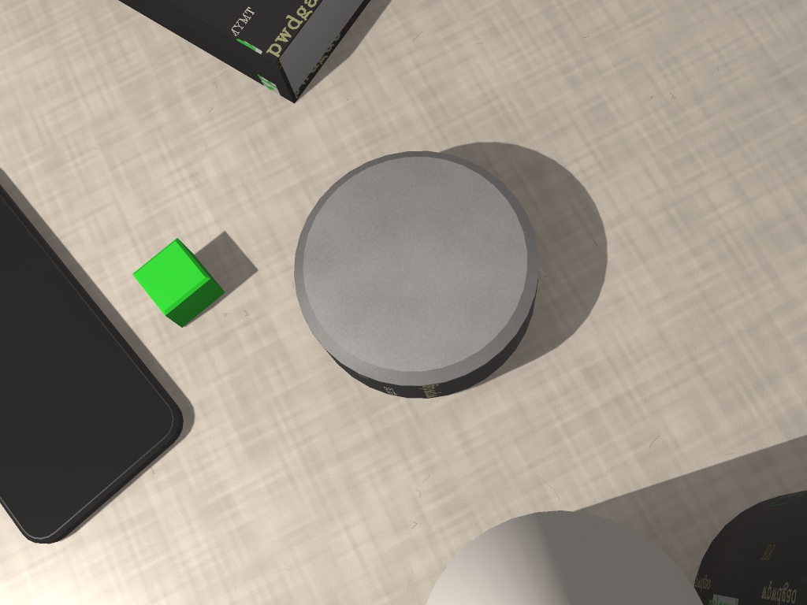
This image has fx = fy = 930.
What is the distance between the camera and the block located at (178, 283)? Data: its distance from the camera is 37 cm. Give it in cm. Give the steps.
Depth ≈ 37.0 cm (from the question)
There's nothing to calculate: the depth is 37.0 cm.
